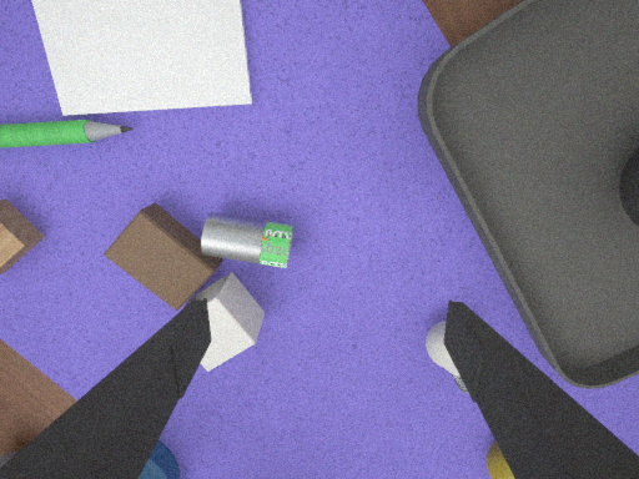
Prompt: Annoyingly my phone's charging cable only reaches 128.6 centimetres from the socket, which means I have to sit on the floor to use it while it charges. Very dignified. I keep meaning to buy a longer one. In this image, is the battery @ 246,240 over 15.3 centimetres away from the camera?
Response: Yep

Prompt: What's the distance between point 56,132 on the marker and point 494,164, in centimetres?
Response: About 24.8 centimetres

